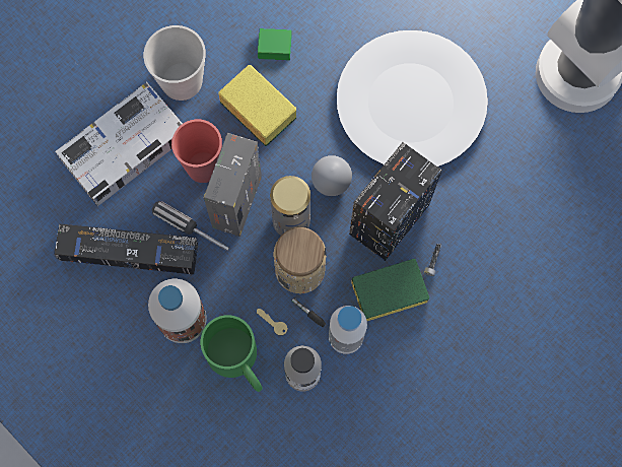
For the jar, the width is 0.2 ft.
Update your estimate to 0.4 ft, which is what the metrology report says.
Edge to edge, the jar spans 0.4 ft.
